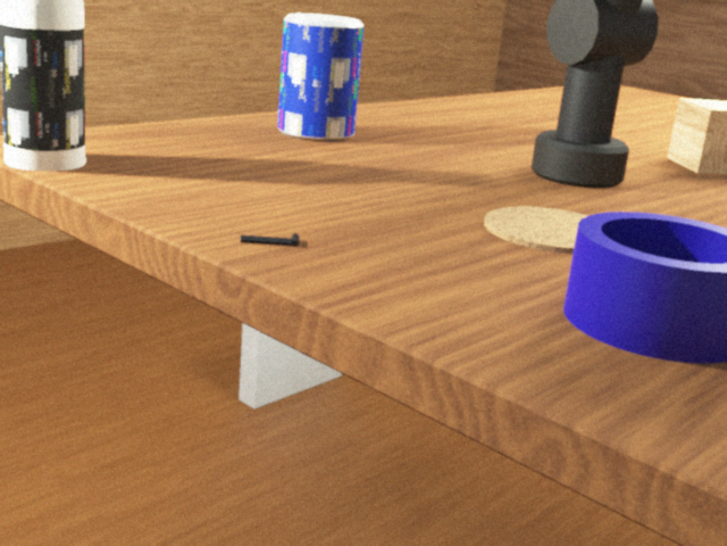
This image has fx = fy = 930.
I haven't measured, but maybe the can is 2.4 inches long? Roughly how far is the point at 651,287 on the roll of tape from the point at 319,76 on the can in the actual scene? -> 18.6 inches
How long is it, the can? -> 4.5 inches
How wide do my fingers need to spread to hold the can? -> 2.8 inches
